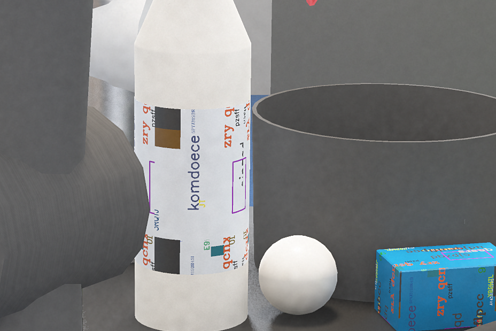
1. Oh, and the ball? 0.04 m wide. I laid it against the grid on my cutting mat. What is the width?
0.04 m.
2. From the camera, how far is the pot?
0.96 m.
